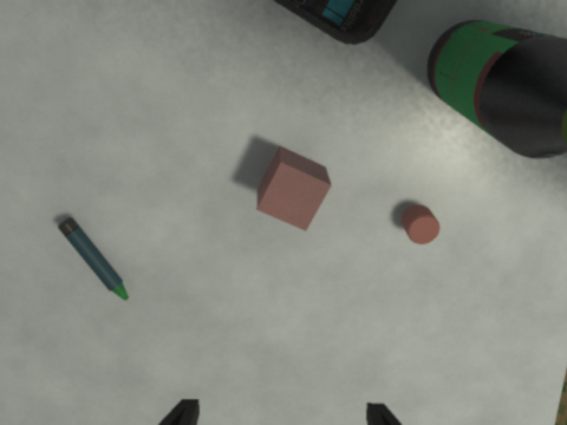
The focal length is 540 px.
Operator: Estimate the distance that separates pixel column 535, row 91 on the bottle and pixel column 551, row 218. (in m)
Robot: 0.219
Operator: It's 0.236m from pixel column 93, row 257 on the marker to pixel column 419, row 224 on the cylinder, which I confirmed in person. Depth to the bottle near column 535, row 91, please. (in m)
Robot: 0.235
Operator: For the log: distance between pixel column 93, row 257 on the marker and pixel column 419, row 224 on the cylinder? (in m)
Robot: 0.236
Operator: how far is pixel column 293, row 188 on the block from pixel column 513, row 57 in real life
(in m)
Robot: 0.153
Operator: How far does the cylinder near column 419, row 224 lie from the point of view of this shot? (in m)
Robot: 0.381
